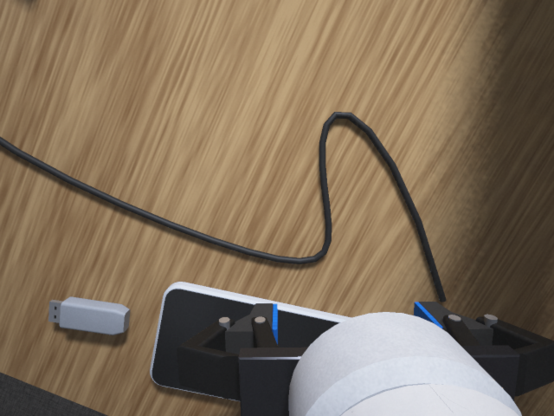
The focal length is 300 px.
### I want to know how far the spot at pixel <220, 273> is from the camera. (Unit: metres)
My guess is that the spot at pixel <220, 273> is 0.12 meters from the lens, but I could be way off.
0.196 meters

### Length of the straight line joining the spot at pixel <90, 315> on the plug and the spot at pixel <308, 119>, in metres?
0.185 meters

